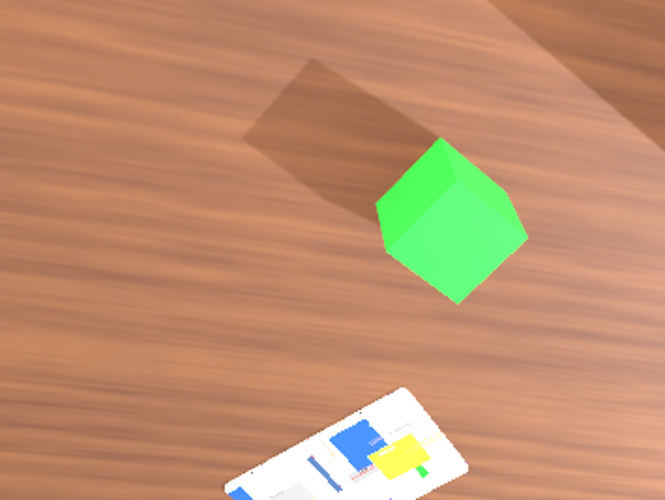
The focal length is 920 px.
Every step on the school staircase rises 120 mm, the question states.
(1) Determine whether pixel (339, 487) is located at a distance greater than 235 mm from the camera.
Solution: yep
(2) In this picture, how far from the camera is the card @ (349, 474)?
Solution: 372 mm
